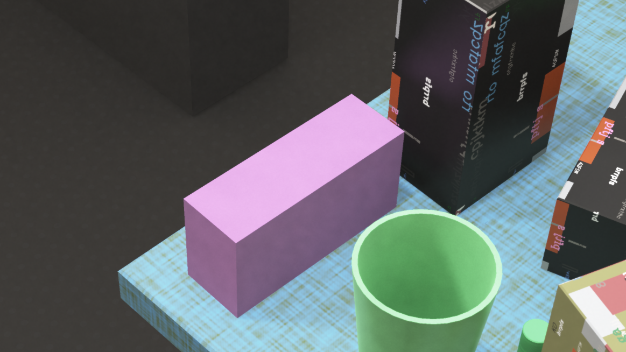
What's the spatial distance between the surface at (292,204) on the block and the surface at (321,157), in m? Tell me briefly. About 0.042 m.
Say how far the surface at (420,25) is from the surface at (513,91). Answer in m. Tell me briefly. Around 0.076 m.
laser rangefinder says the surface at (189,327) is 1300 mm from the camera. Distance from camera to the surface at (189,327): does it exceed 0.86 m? yes
